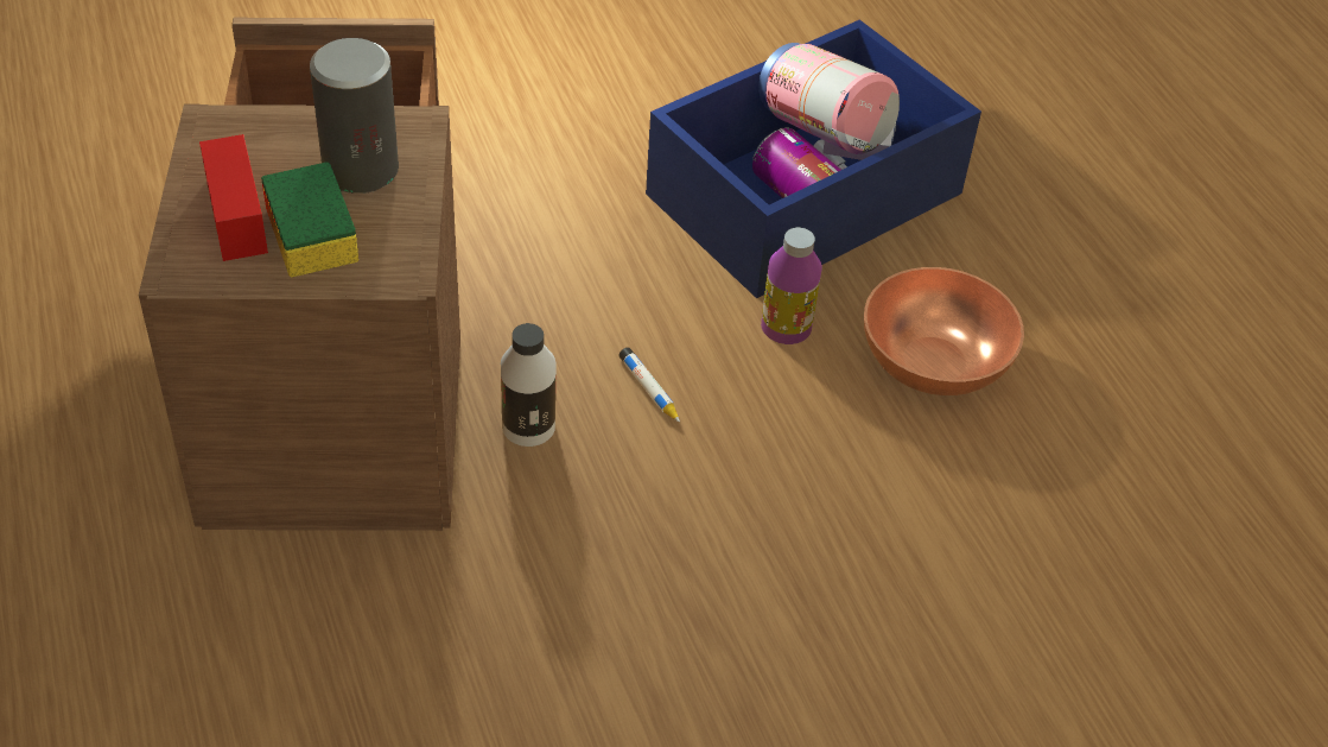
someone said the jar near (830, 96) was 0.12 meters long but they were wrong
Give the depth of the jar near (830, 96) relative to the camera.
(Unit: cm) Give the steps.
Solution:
Real span: about 15.8 cm
Edge pixels: (764, 64), (893, 126)
Span in pixels = sqrt((893 - 764)^2 + (126 - 64)^2) = 143 px
Focal length: about 1700 px
Distance from the camera = focal length * real span / span in pixels = 1700 * 15.8 / 143 = 187.8 cm
